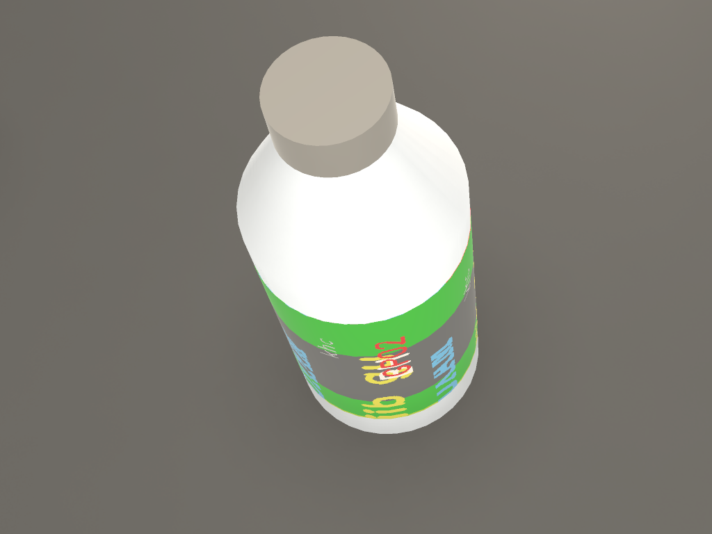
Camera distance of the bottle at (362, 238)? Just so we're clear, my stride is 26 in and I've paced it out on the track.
10.1 in
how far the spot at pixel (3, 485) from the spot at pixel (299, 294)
6.2 in
